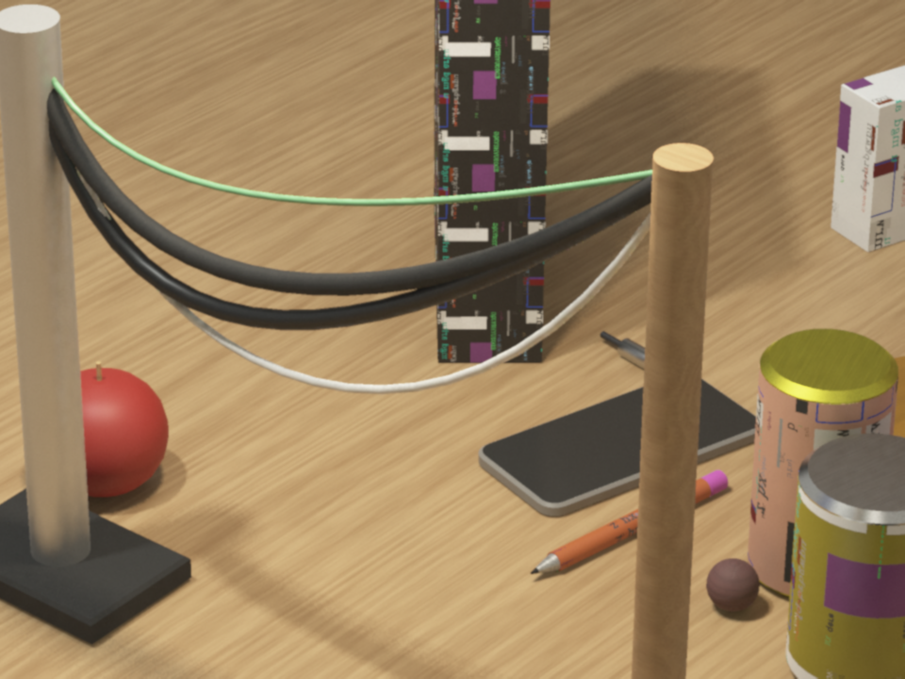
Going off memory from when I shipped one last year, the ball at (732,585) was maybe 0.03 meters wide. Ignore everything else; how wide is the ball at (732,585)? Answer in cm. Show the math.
Depth ~ 163.4 cm
Edge pixels: (706, 584), (759, 584)
Size in pixels = 759 - 706 = 53 px
Focal length ~ 3370 px
Real size = depth * size in pixels / focal length = 163.4 * 53 / 3370 = 2.6 cm
